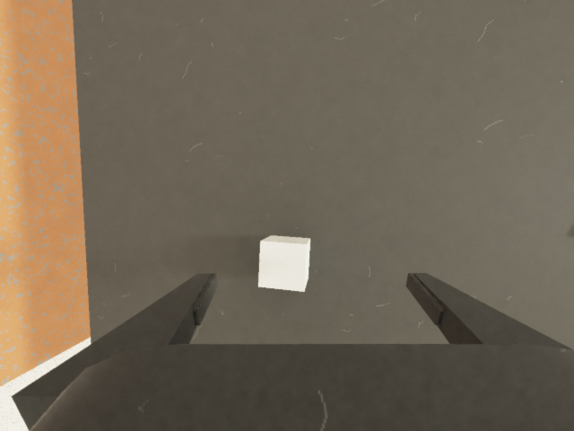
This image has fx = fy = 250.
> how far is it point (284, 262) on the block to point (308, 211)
4.2 cm
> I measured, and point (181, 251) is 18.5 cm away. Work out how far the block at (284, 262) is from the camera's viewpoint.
14.4 cm
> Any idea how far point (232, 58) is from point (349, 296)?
18.2 cm
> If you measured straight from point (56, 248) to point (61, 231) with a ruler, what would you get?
2.3 cm
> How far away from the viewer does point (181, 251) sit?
18.5 cm
